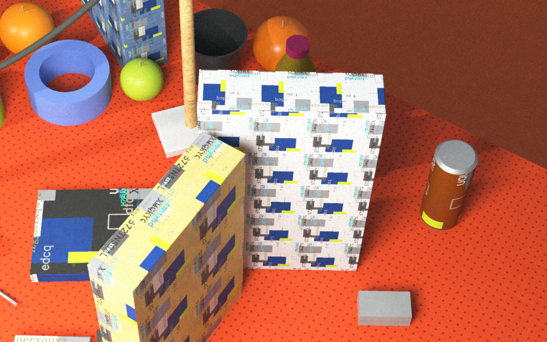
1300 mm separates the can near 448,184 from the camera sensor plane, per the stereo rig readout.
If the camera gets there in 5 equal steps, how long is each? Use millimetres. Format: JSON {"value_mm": 260}
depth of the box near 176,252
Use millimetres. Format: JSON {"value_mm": 1049}
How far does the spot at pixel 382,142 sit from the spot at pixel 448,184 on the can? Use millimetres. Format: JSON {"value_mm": 185}
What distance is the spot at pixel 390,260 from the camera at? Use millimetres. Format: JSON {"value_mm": 1358}
